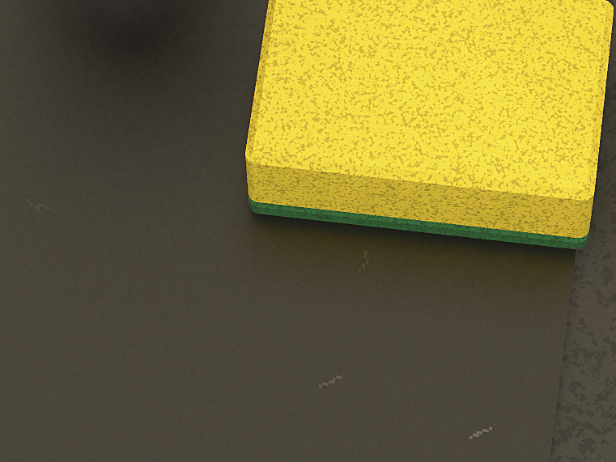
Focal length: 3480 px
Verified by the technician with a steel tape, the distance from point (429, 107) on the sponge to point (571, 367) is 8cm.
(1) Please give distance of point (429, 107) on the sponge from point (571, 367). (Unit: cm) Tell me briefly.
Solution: It's 8cm, as stated.
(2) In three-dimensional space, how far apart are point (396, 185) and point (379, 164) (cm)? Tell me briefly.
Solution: I get 0.8cm.
